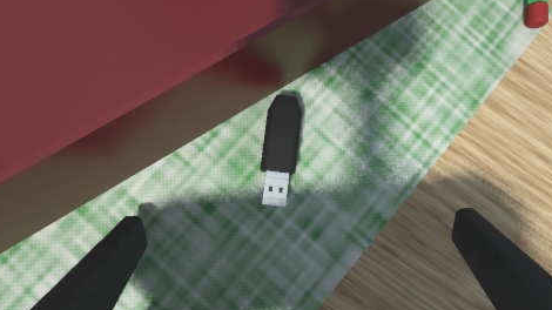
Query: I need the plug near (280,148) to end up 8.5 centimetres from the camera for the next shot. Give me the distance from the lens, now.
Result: The camera is 11.9 centimetres from the plug near (280,148).
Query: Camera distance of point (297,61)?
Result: I'd say 11.4 centimetres.
